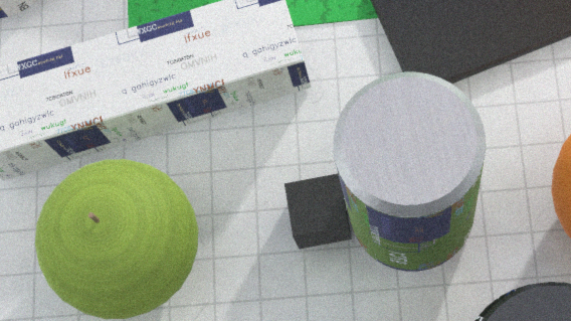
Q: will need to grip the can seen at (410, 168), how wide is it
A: approximately 6.1 cm
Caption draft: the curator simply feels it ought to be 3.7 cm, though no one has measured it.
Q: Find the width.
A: approximately 6.1 cm
